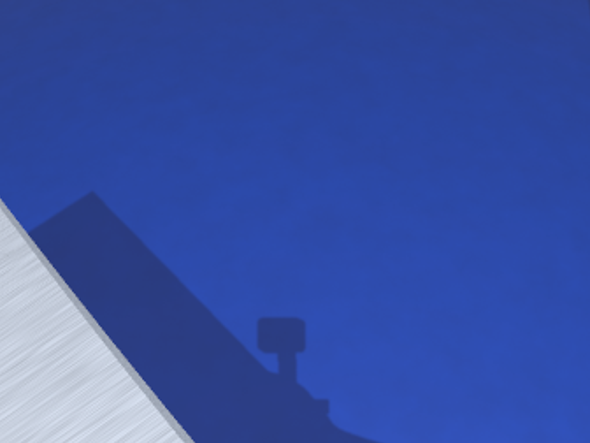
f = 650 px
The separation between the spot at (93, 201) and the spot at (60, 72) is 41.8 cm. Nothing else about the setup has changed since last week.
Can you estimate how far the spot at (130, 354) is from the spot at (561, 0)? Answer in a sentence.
I get 125 cm.

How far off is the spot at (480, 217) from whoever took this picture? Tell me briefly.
98.8 cm from the camera.

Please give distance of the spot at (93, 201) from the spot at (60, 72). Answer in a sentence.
I'll go with the given 41.8 cm.

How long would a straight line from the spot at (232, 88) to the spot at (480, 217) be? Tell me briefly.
Straight line: 52.5 cm.

